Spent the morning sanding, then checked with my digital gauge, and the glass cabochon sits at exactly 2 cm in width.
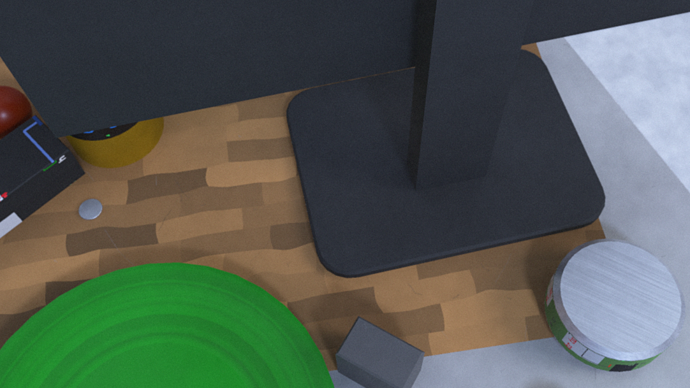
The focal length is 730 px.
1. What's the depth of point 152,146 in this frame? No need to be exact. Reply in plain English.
The camera sees point 152,146 at a depth of 58 cm.
